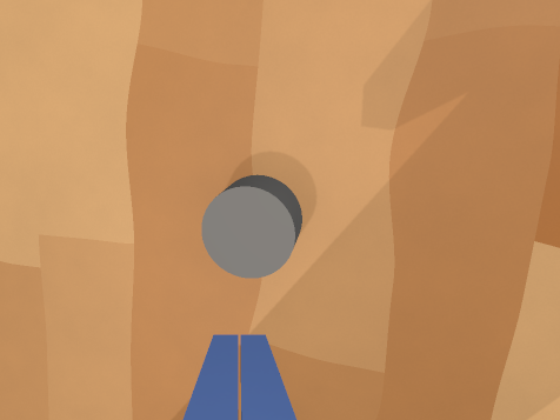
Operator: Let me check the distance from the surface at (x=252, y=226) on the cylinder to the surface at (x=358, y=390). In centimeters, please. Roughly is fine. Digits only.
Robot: 10
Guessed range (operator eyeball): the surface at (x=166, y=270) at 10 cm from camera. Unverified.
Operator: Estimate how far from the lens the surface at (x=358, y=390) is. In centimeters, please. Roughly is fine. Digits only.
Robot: 24
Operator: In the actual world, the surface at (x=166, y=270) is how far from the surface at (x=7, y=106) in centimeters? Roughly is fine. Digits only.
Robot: 11
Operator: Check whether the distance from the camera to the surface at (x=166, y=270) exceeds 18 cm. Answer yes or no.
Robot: yes
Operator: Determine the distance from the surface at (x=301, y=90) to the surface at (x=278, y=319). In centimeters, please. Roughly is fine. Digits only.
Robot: 11
